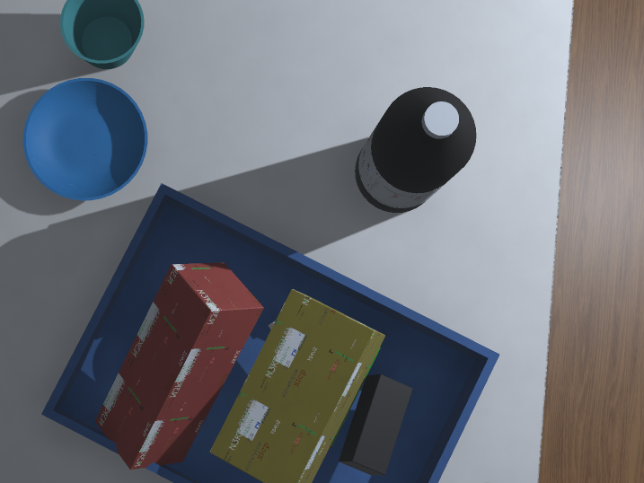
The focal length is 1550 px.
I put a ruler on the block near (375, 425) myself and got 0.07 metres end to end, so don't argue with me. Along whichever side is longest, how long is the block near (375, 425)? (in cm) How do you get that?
Actual size ≈ 7.0 cm (from the question)
So the length is 7.0 cm.
